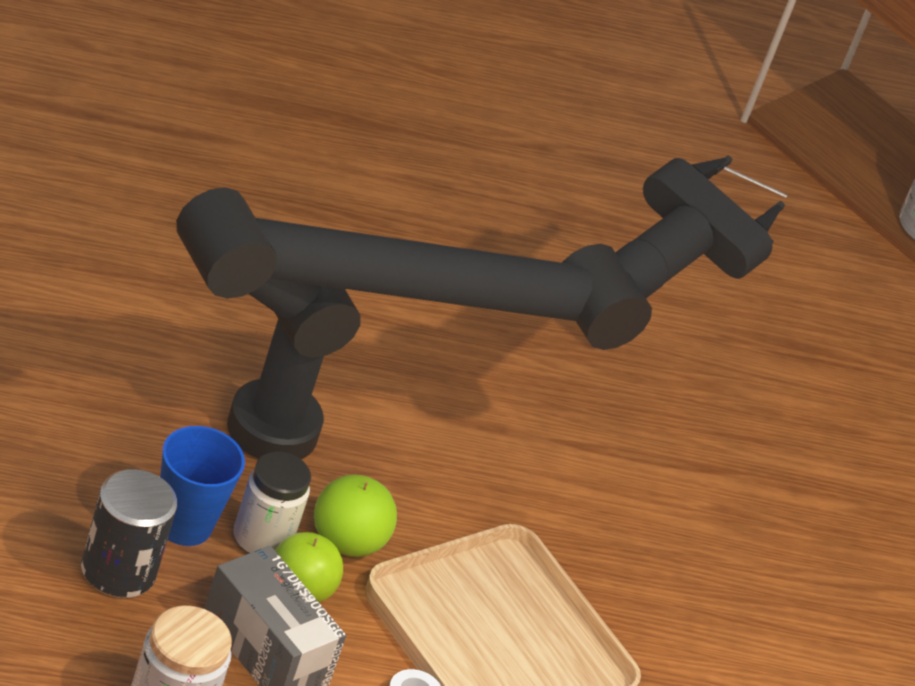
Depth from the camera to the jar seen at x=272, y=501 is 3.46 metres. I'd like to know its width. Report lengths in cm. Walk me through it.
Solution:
Depth = 346.0 cm (given)
Edges: (244, 495), (302, 513)
Span in pixels = √((302 − 244)² + (513 − 495)²) = 61 px
Focal length ≈ 3540 px
Physical span = depth × span in pixels ÷ focal length = 346.0 × 61 ÷ 3540 = 6.0 cm
